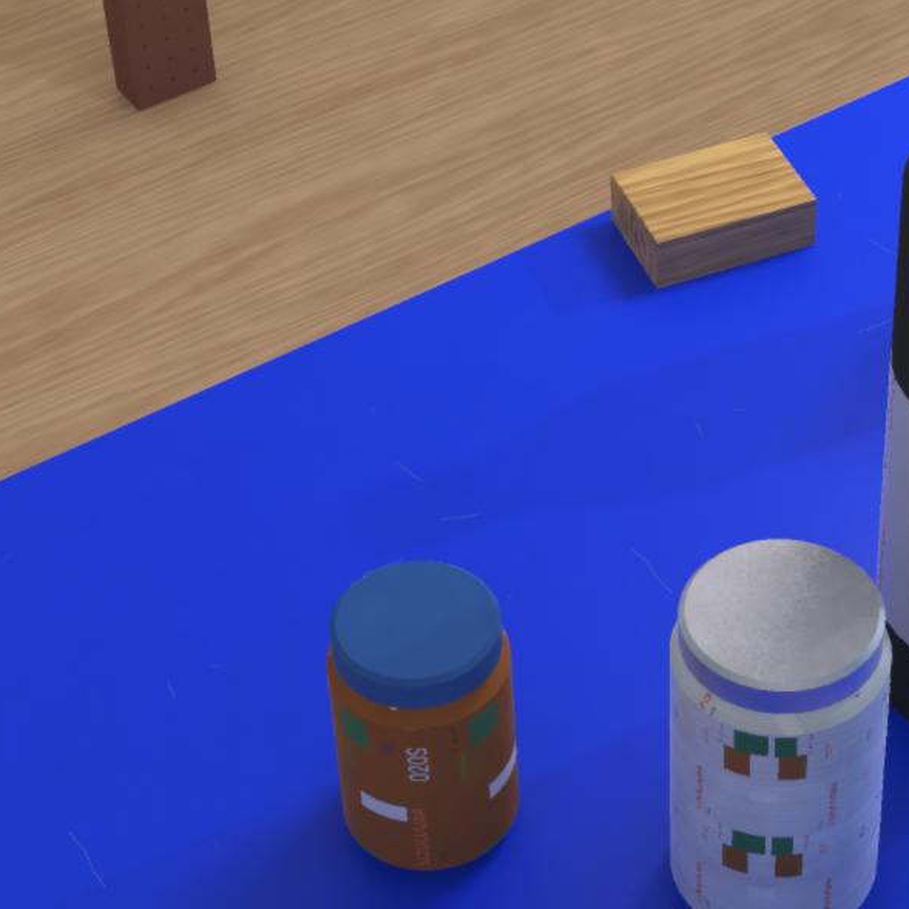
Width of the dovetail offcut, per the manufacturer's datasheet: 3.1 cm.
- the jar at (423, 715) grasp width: 6.1 cm
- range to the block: 127.4 cm
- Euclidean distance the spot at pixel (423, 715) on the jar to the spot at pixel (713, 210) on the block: 36.2 cm
